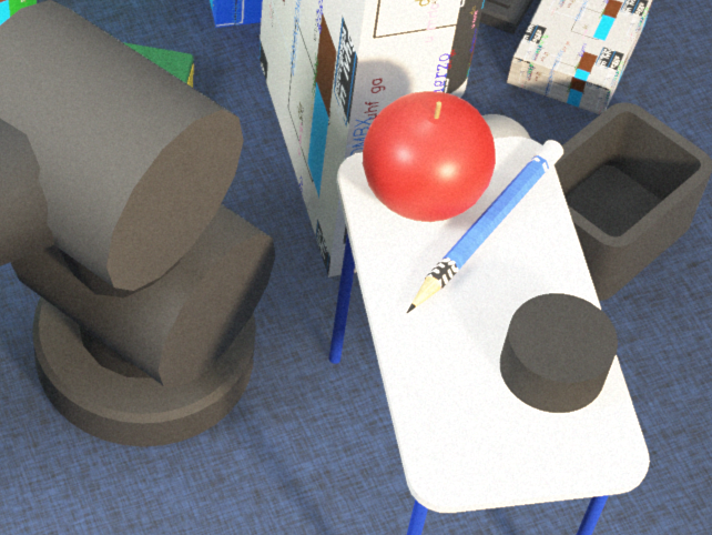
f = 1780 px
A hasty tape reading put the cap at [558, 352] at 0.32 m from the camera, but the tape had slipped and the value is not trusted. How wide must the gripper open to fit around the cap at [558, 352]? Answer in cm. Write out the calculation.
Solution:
Distance from the camera ≈ 85.1 cm
Edges: (506, 336), (609, 370)
Apparent size = √((609 − 506)² + (370 − 336)²) = 108 px
Actual size = distance from the camera × apparent size / focal length = 85.1 × 108 / 1780 = 5.2 cm
